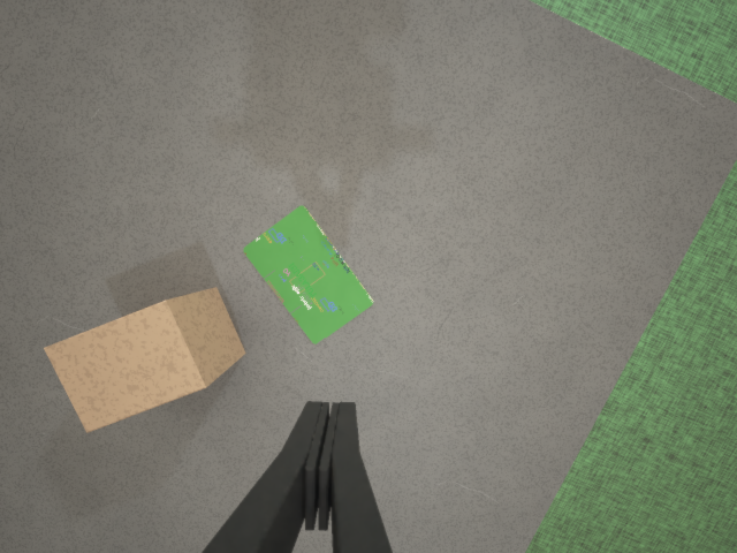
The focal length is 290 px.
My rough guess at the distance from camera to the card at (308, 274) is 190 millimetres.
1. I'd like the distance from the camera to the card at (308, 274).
208 millimetres.
